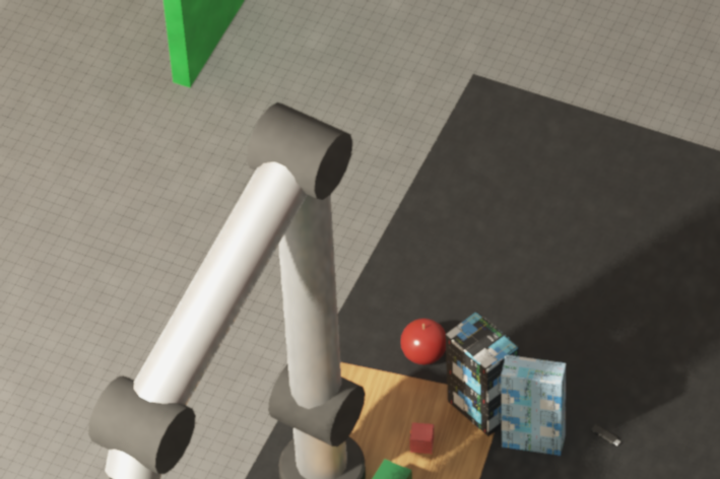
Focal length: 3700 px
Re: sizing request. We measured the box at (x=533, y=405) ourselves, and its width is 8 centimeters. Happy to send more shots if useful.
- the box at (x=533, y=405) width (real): 8 centimeters.
